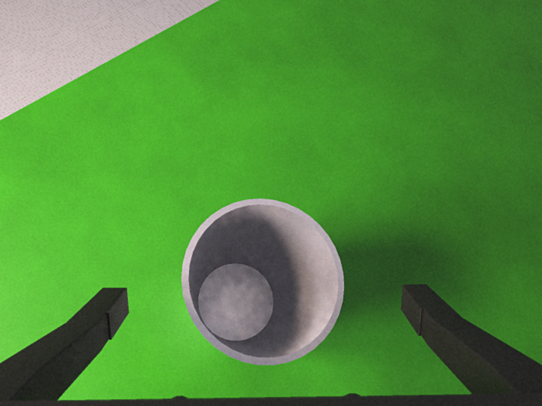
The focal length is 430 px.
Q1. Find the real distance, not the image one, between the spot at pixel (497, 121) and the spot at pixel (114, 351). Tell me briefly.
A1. About 14 inches apart.

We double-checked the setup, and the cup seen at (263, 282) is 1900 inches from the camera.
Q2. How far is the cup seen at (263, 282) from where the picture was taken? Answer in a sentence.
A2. Roughly 11 inches. The 1900 inches figure must have the wrong number or unit.

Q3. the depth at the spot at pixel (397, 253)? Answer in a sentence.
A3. The spot at pixel (397, 253) sits about 12 inches away.

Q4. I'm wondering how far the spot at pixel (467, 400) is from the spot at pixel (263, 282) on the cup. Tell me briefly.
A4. About 8 inches apart.

